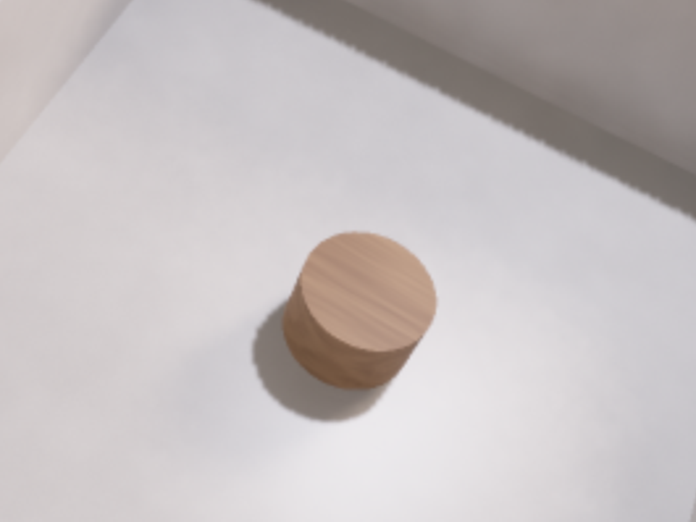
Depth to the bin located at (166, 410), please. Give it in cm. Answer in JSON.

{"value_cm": 33.8}

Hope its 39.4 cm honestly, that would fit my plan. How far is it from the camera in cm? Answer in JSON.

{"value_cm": 33.8}

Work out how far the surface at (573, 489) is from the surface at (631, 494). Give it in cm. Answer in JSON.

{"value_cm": 2.1}

